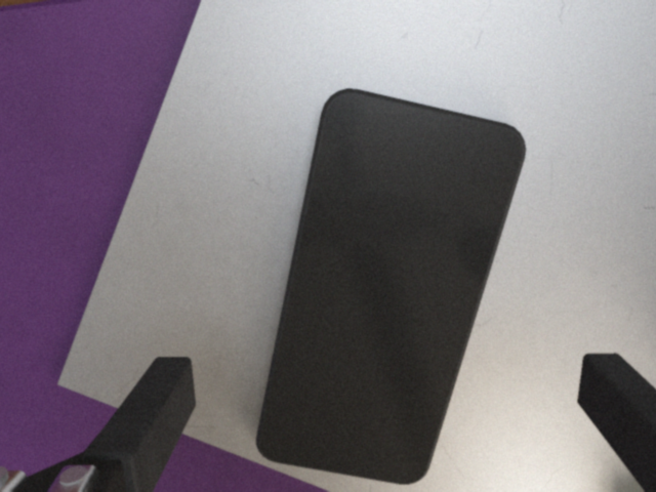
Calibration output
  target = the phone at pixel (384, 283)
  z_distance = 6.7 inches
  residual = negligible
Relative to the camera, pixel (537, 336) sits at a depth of 7.2 inches.
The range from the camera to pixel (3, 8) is 6.3 inches.
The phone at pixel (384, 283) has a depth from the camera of 6.7 inches.
